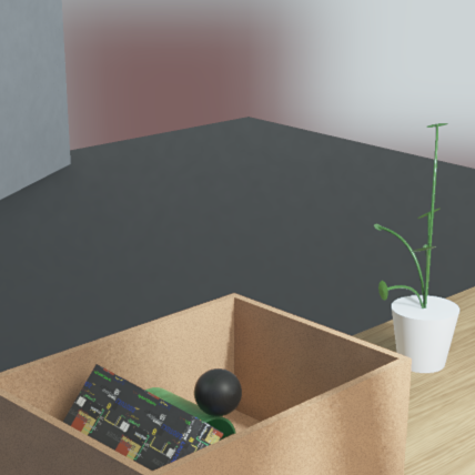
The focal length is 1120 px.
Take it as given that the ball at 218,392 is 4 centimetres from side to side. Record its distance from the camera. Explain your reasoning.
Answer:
Actual span ~ 4.0 cm (as stated)
Opposite edges: (194, 392), (241, 392)
Span in the image = 241 - 194 = 47 px
Depth = focal length * actual span / span in the image = 1120 * 4.0 / 47 = 95.3 cm
